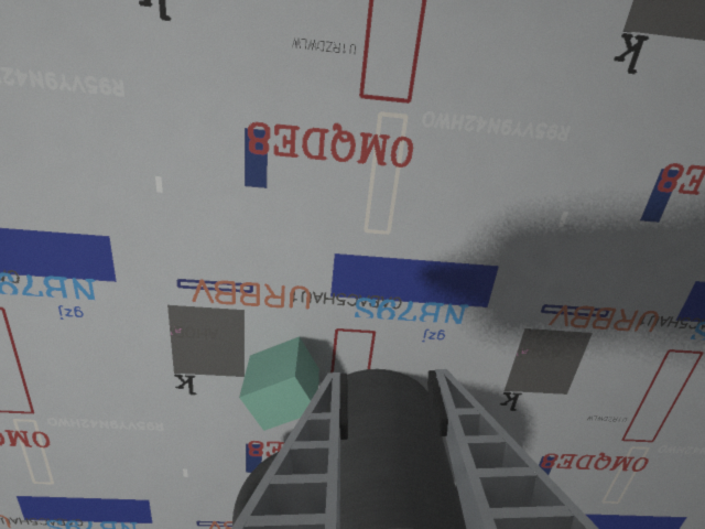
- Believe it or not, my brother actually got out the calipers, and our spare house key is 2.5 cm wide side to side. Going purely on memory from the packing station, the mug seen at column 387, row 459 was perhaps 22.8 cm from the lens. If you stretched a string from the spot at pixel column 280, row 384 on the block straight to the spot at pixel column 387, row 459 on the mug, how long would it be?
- approximately 5.8 cm
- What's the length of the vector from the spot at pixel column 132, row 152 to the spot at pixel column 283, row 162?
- approximately 6.3 cm
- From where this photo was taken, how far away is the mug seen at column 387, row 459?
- approximately 19.4 cm
